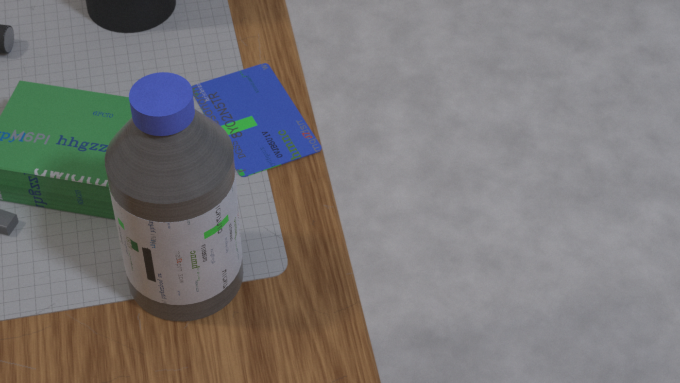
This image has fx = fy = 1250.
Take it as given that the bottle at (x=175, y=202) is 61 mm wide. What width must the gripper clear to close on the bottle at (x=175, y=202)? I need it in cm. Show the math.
Actual span ≈ 6.1 cm (as stated)
So the width is 6.1 cm.
